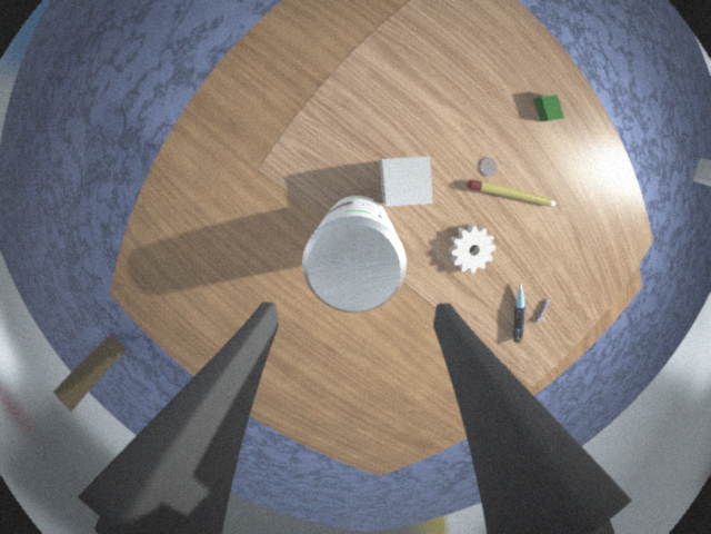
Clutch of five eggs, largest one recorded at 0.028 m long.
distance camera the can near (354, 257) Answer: approx. 0.153 m
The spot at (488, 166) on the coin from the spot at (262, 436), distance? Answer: approx. 2.16 m
